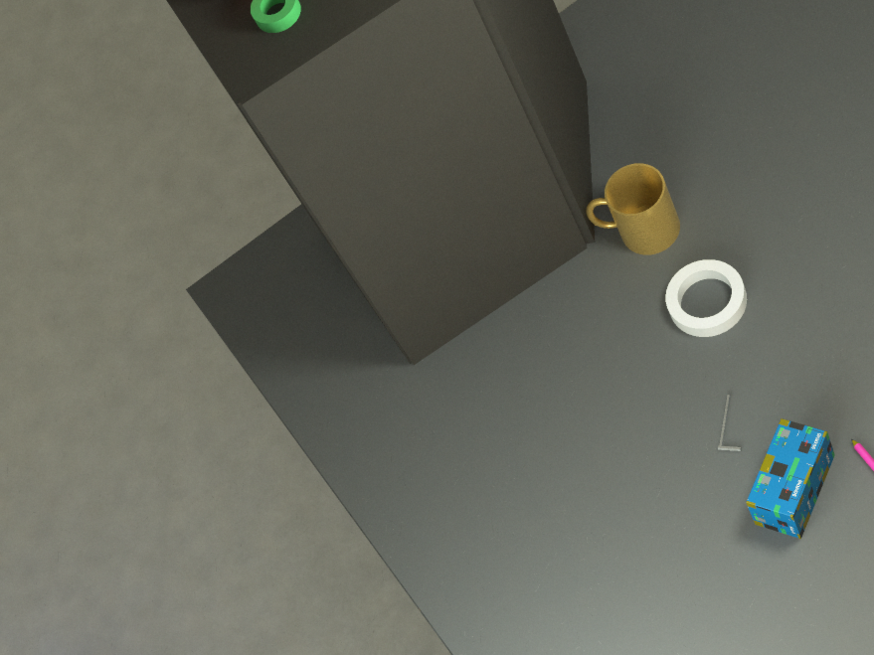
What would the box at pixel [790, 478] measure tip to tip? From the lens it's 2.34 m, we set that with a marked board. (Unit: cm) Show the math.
Distance from the camera = 234.0 cm (given)
Edges: (770, 528), (811, 427)
Size in pixels = √((811 − 770)² + (528 − 427)²) = 109 px
Focal length ≈ 2040 px
Physical size = distance from the camera × size in pixels ÷ focal length = 234.0 × 109 ÷ 2040 = 12.5 cm
